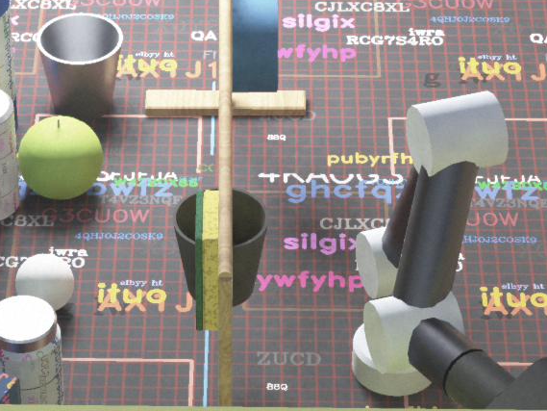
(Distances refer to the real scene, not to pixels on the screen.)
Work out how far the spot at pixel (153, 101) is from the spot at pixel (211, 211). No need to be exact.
I get 0.4 m.
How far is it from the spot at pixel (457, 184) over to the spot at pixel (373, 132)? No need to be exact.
Estimated: 0.6 m.
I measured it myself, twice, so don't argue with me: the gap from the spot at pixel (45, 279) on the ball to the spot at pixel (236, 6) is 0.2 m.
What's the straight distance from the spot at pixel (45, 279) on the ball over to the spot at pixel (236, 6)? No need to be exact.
It comes to 0.2 m.
